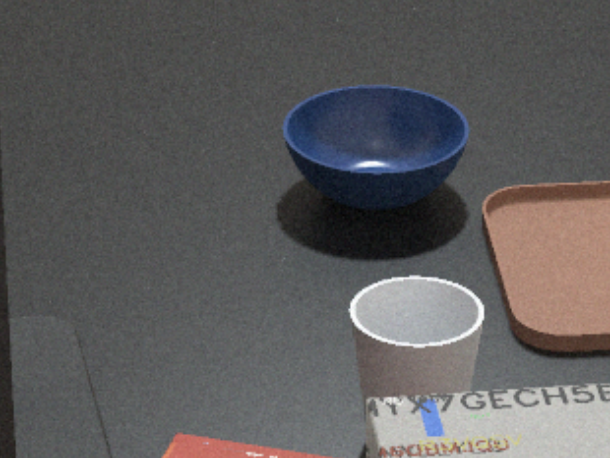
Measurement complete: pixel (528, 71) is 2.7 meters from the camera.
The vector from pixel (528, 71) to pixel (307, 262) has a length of 0.4 meters.
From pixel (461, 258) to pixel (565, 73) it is 0.3 meters.
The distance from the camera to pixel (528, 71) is 2.7 meters.
